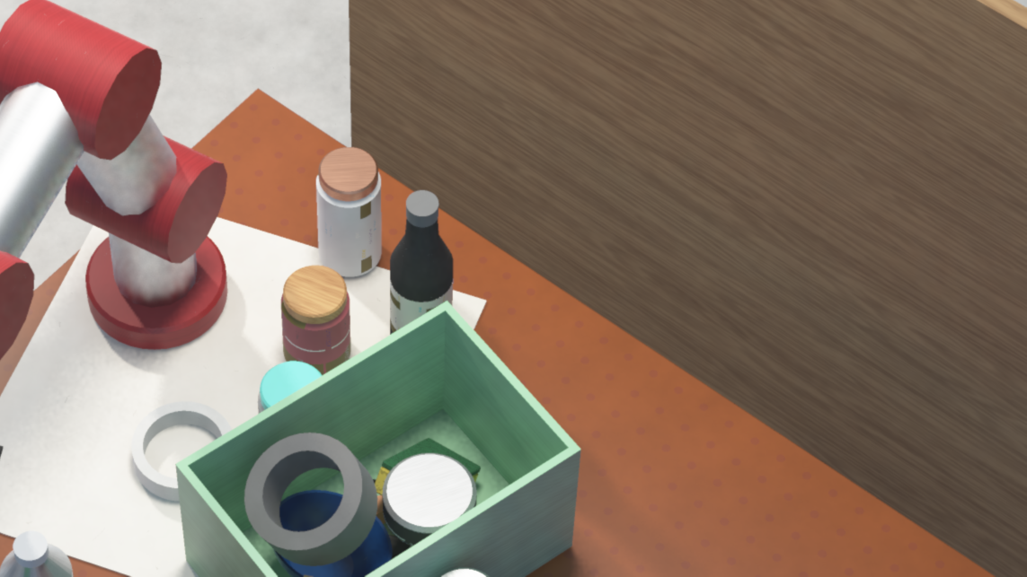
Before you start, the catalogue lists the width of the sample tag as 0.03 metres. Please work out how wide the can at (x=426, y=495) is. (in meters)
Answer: Looks like 0.09 metres.
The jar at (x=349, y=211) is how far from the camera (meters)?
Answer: 2.95 metres.
